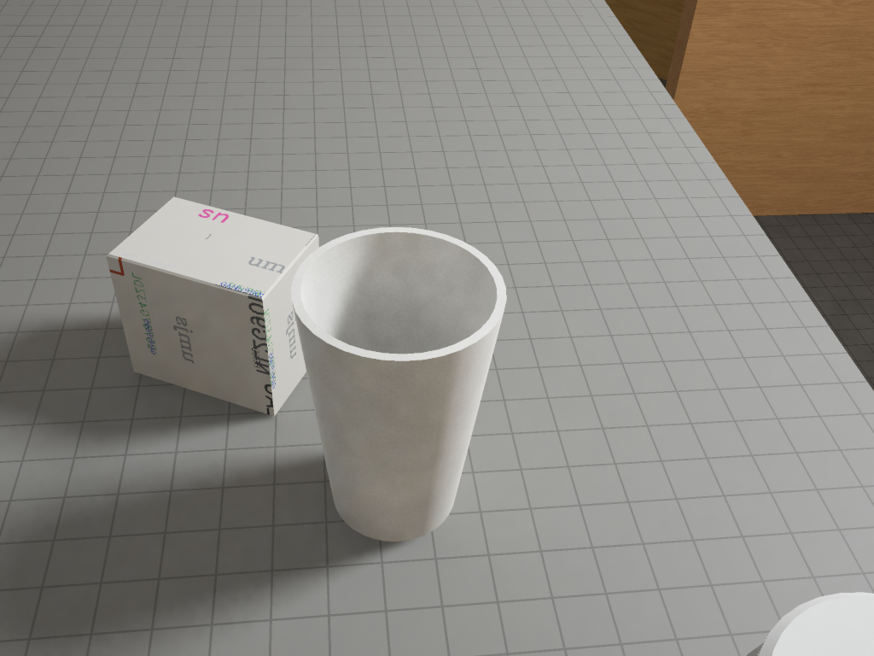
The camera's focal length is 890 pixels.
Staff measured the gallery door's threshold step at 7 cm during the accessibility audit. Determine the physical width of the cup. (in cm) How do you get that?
Distance ≈ 28.8 cm
Edge pixels: (304, 359), (479, 404)
Apparent size = √((479 − 304)² + (404 − 359)²) = 181 px
Actual size = distance × apparent size / focal length = 28.8 × 181 / 890 = 5.9 cm
